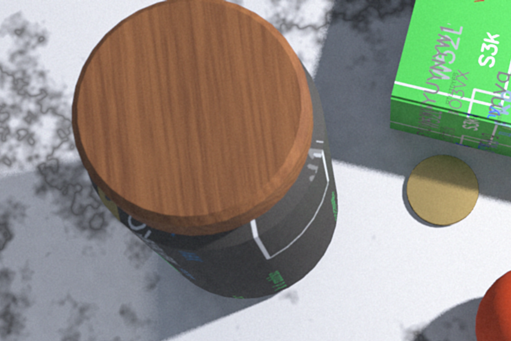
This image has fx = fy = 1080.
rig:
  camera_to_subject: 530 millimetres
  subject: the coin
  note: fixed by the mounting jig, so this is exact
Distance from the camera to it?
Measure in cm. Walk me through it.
Depth ≈ 53.0 cm (your figure)
So the depth is 53.0 cm.
